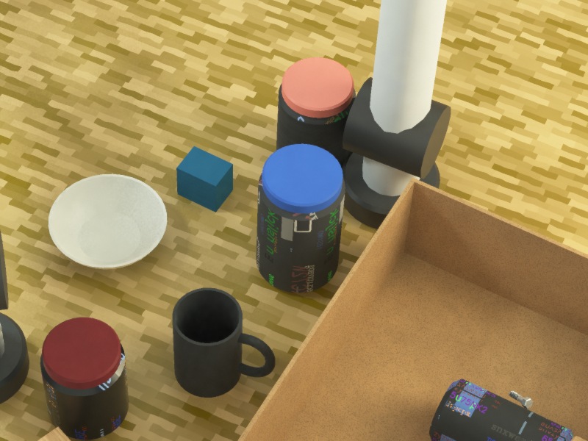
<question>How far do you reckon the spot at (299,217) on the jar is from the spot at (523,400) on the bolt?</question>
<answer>0.28 m</answer>
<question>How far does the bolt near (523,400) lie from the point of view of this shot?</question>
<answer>1.56 m</answer>
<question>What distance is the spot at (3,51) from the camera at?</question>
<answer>1.89 m</answer>
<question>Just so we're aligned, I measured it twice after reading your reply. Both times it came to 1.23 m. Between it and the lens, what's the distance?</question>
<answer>1.23 m</answer>
